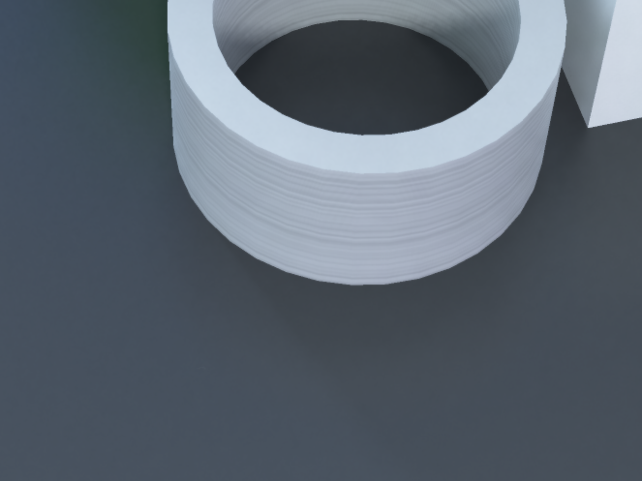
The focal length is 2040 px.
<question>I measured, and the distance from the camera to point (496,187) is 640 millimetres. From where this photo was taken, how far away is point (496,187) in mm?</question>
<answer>You said it's 640 millimetres.</answer>
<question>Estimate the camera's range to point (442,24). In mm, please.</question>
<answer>707 millimetres from the camera.</answer>
